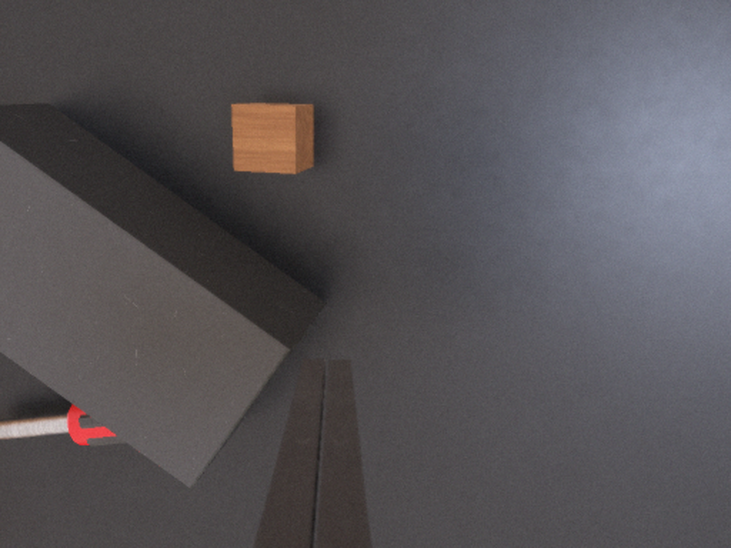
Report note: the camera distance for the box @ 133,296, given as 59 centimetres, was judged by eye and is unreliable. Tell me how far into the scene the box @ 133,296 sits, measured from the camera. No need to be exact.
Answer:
around 23 centimetres
